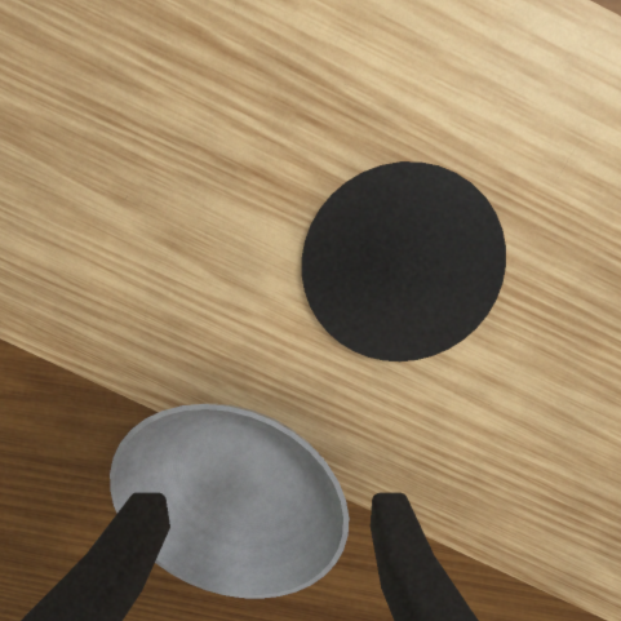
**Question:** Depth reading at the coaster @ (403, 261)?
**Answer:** In camera coordinates, the coaster @ (403, 261) has a depth of 0.178 metres.

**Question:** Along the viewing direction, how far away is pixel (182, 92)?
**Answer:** Seen from the camera, pixel (182, 92) lies at a depth of 0.175 metres.

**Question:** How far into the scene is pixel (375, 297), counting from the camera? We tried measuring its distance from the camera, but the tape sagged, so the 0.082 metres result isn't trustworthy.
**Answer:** The distance from the camera to pixel (375, 297) is 0.185 metres.

